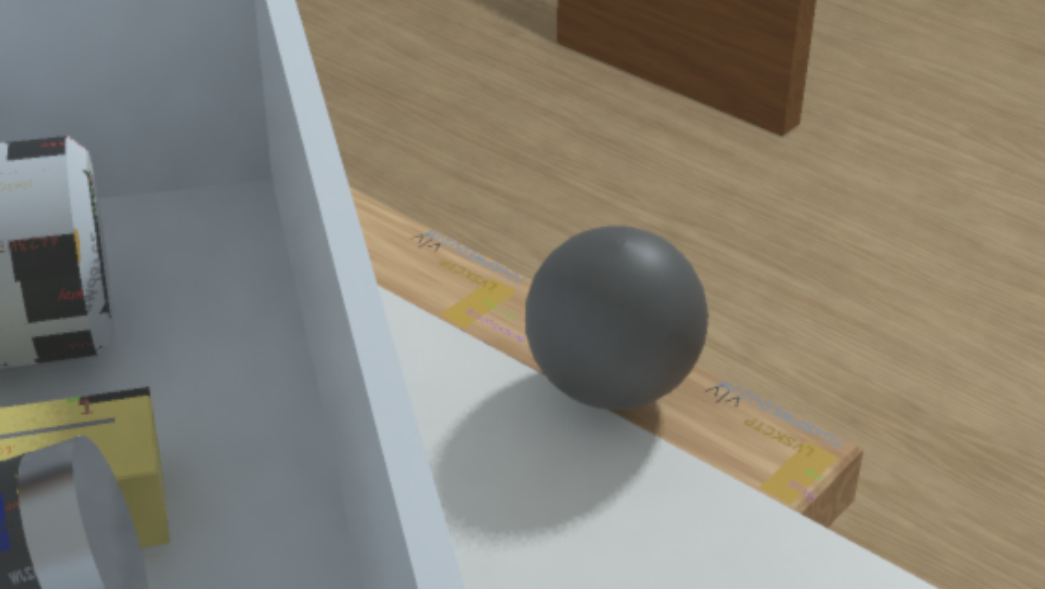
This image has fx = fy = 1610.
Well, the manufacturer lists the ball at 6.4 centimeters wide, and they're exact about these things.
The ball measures 6.4 centimeters across.
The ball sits 54.7 centimeters from the camera.
